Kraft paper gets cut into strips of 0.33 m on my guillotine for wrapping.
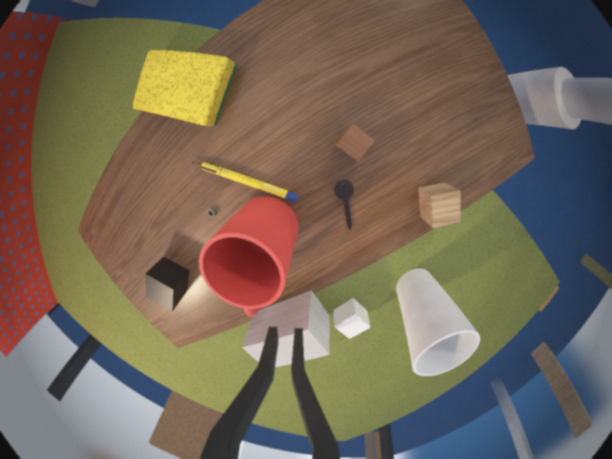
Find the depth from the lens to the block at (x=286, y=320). 0.245 m
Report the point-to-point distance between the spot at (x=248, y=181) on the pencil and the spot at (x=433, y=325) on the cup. 0.22 m
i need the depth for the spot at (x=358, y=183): 0.218 m
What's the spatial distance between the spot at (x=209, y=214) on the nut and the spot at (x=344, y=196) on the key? 0.148 m
